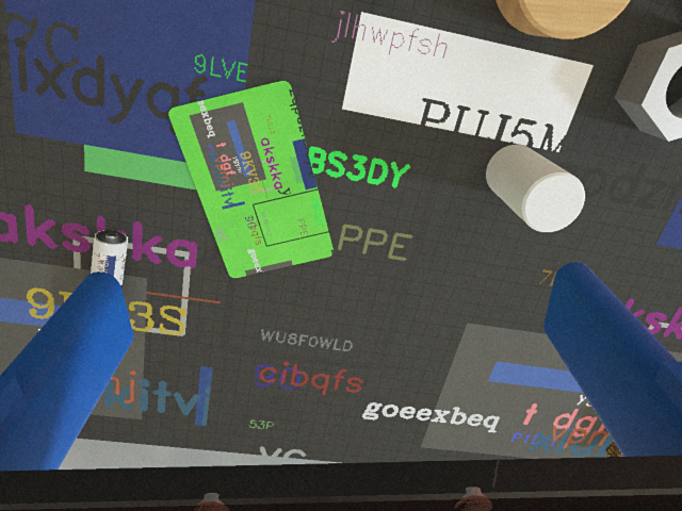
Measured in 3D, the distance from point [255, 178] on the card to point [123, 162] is 6cm.
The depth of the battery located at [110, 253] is 22cm.
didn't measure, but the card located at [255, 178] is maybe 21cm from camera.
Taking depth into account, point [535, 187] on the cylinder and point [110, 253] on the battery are 18cm apart.
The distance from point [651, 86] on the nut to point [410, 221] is 11cm.
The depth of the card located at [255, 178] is 23cm.
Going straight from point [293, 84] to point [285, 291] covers 10cm.
